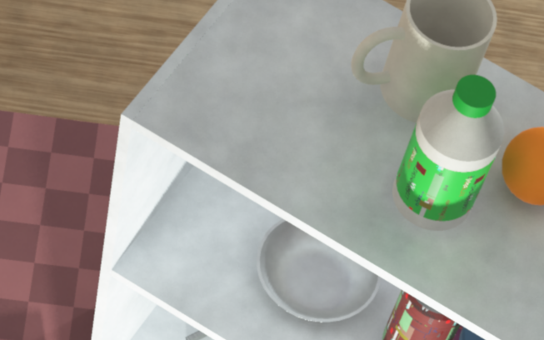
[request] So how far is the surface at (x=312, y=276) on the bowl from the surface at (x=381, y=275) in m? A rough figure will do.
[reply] 0.3 metres
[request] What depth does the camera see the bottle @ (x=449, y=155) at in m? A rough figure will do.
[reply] 1.3 metres
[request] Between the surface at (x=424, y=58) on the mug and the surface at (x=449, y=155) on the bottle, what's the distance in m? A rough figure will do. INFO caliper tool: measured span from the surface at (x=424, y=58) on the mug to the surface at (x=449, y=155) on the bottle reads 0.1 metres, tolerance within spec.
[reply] 0.1 metres
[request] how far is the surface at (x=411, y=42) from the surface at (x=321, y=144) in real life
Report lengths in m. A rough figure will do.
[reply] 0.1 metres
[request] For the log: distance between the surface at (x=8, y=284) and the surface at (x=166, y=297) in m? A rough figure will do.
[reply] 0.6 metres
